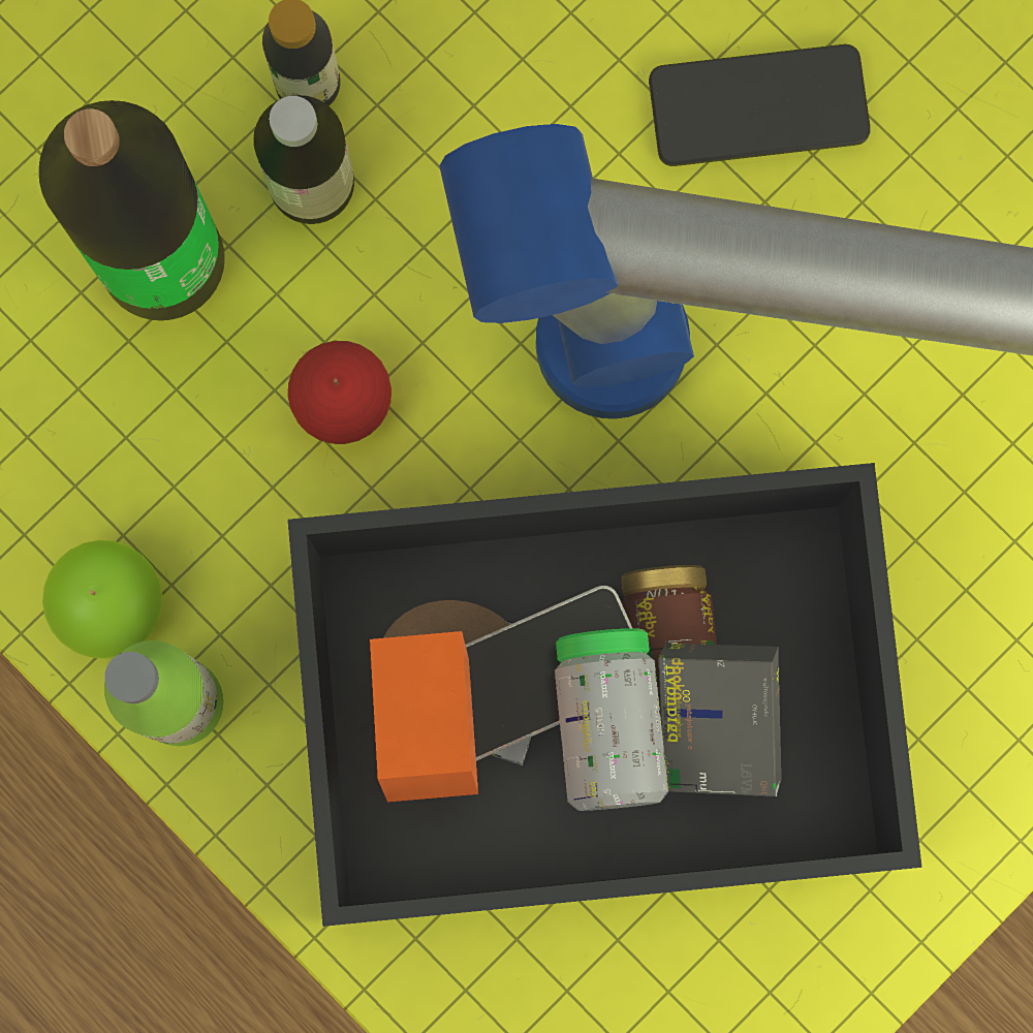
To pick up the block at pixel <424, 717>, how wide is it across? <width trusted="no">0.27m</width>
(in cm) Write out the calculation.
Depth ≈ 162.9 cm
Endpoints: (375, 720), (472, 713)
Apparent size = √((472 - 375)² + (720 - 713)²) = 97 px
Focal length ≈ 2610 px
Actual size = depth · apparent size / focal length = 162.9 · 97 / 2610 = 6.1 cm
